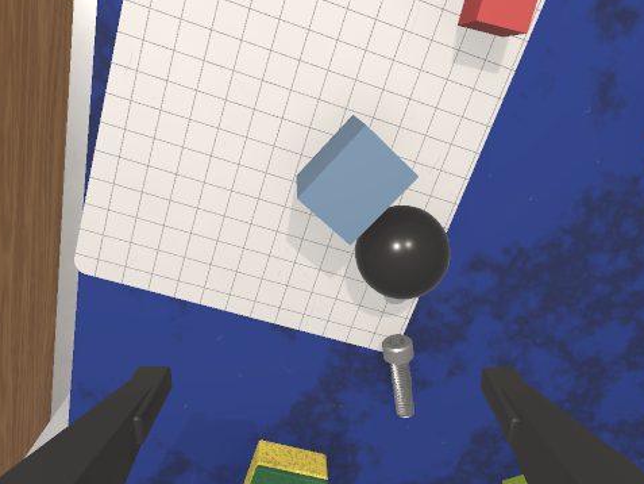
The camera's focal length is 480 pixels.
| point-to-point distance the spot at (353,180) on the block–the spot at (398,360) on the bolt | 0.168 m |
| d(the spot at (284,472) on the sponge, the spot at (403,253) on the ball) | 0.227 m |
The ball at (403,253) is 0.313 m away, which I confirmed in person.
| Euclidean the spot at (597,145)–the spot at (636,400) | 0.25 m |
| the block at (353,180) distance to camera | 0.292 m |
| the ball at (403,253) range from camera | 0.313 m |
